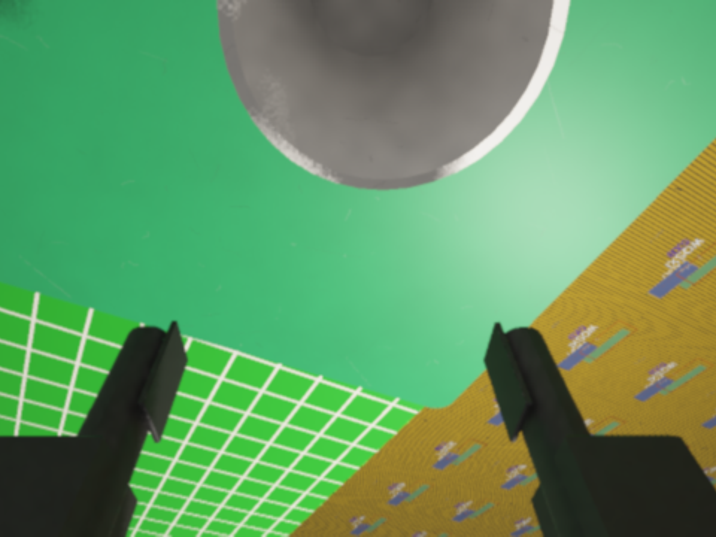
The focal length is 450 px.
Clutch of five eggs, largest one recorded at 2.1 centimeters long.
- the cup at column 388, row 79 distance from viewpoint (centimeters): 15.4
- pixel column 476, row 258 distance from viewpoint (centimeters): 23.5
